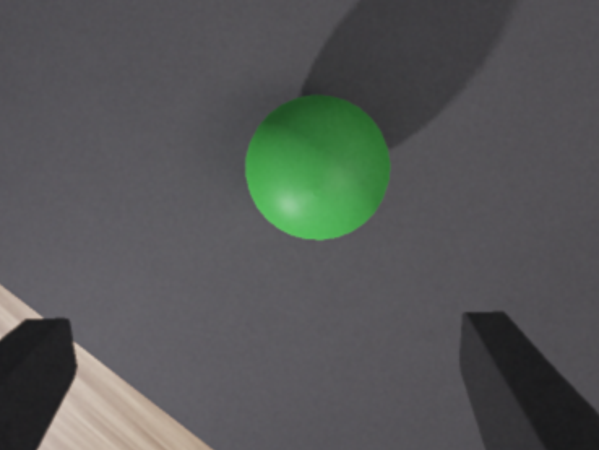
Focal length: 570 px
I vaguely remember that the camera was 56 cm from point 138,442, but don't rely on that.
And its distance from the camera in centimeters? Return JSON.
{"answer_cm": 27.7}

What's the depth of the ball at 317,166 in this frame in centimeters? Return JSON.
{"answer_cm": 16.7}

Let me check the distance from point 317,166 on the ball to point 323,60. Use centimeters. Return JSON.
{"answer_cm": 5.4}

